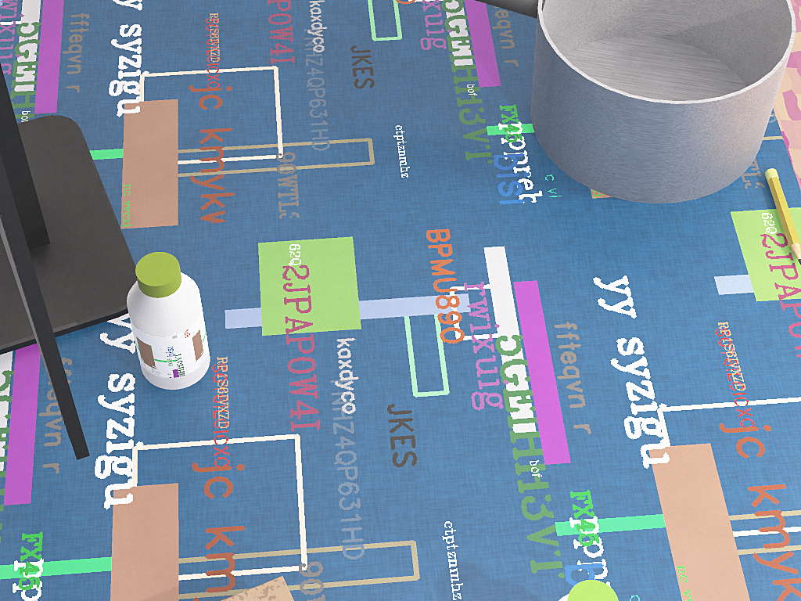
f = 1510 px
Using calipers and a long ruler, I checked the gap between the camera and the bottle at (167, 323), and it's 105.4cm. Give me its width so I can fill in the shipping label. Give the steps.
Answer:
Depth: about 105.4 cm, as given
Edge pixels: (131, 326), (203, 314)
Span in pixels = sqrt((203 - 131)^2 + (326 - 314)^2) = 73 px
Actual span = depth * span in pixels / focal length = 105.4 * 73 / 1510 = 5.1 cm
